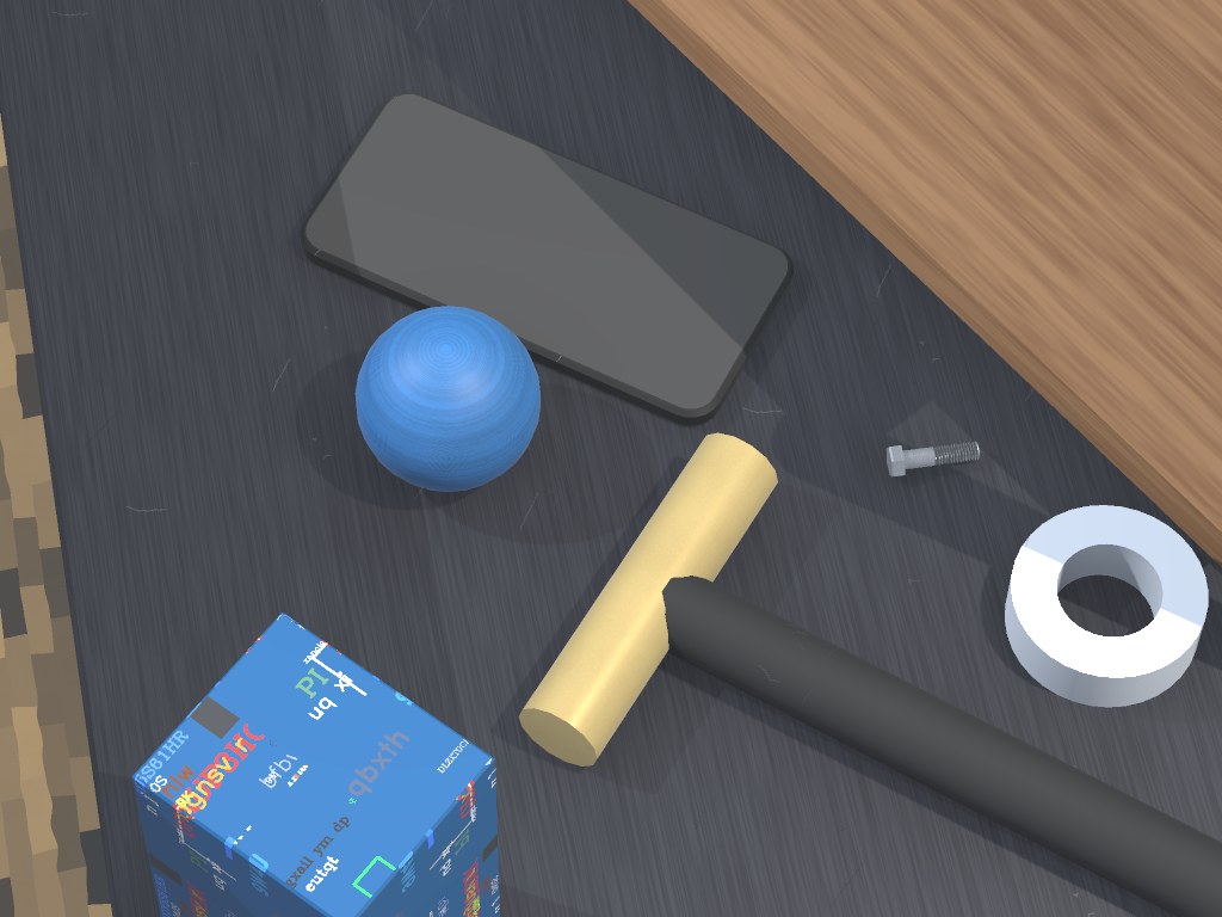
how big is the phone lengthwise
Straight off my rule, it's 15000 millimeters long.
Roughly 149 millimeters. The 15000 millimeters figure must have the wrong number or unit.
